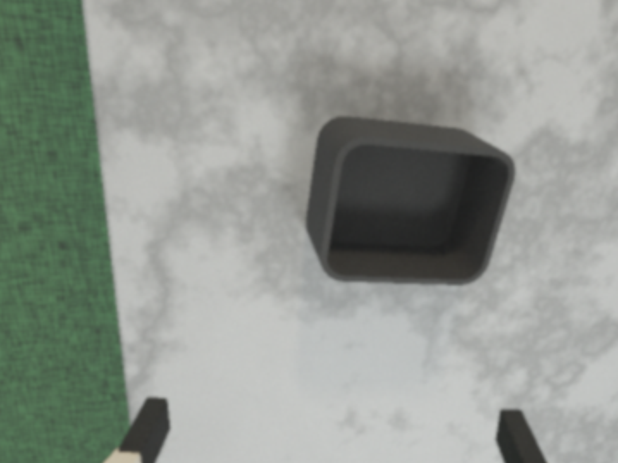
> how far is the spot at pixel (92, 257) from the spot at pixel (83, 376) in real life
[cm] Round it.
around 29cm
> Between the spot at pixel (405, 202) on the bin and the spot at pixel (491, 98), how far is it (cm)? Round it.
around 8cm
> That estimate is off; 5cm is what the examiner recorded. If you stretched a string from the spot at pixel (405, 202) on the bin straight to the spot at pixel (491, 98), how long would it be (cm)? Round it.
5cm
